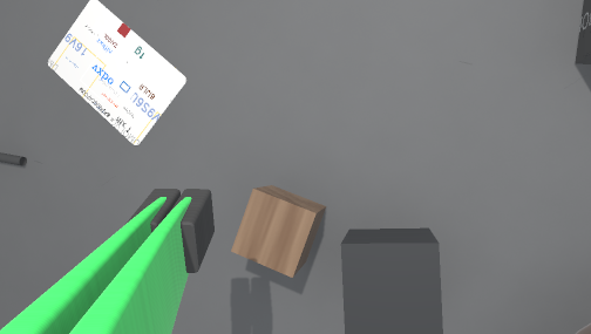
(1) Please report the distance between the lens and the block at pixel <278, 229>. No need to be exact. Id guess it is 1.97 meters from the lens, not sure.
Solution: Around 0.2 meters.
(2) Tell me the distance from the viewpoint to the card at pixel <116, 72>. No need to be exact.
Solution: That's 0.26 meters.
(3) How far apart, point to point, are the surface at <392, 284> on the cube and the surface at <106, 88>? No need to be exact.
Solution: About 0.21 meters, straight-line.
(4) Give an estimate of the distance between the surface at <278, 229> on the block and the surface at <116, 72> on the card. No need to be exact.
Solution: Roughly 0.15 meters.
